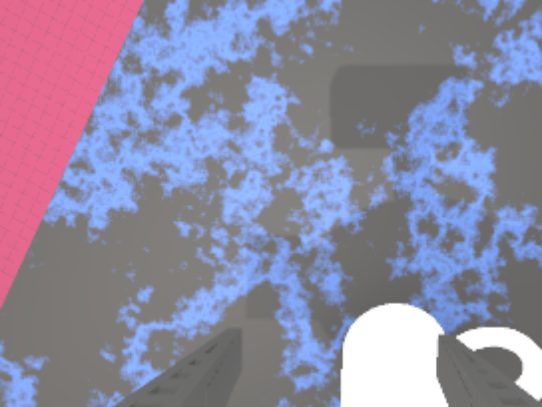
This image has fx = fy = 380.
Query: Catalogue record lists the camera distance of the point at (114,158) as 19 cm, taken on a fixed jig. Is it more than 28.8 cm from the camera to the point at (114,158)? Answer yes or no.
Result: No.
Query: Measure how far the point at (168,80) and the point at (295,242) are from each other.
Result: It comes to 9.3 cm.
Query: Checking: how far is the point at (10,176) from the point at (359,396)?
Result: It comes to 88.3 cm.
